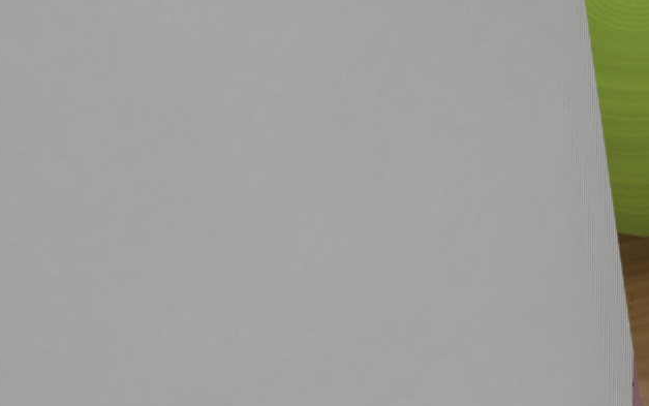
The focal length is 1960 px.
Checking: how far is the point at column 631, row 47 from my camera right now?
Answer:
The point at column 631, row 47 has a depth from the camera of 38.2 centimeters.
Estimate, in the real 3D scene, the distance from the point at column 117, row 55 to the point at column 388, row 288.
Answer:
The 3D distance between the point at column 117, row 55 and the point at column 388, row 288 comes to 3.1 centimeters.
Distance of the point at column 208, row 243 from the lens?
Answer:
Measured from the camera, the point at column 208, row 243 is 15.6 centimeters away.
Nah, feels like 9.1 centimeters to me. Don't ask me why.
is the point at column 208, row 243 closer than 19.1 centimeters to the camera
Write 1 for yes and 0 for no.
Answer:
1
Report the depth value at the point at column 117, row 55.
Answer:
The z-distance from the camera to the point at column 117, row 55 is 14.8 centimeters.
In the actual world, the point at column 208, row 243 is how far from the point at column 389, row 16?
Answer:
The distance from the point at column 208, row 243 to the point at column 389, row 16 is 2.3 centimeters.
